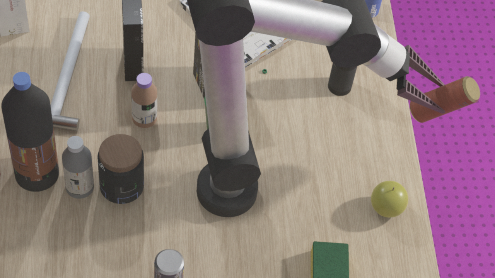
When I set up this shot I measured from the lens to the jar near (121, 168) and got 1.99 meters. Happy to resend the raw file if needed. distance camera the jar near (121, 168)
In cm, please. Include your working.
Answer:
Distance from the camera = 199.0 cm (given)
Answer: 199.0 cm
